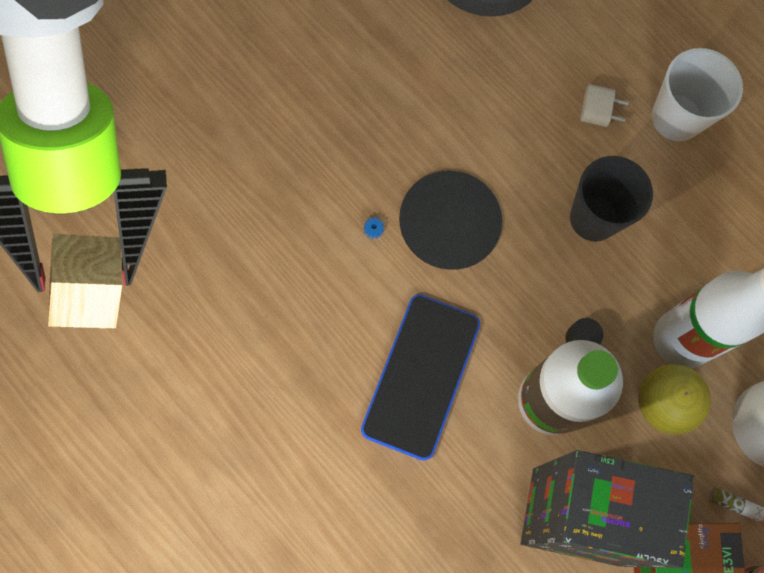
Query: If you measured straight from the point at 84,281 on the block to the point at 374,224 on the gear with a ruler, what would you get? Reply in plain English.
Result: The distance from the point at 84,281 on the block to the point at 374,224 on the gear is 0.356 m.
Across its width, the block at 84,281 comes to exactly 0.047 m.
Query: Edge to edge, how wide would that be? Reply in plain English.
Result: Edge to edge, the block at 84,281 spans 0.047 m.
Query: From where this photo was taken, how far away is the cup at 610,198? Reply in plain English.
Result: The scene depth at the cup at 610,198 is 1.004 m.
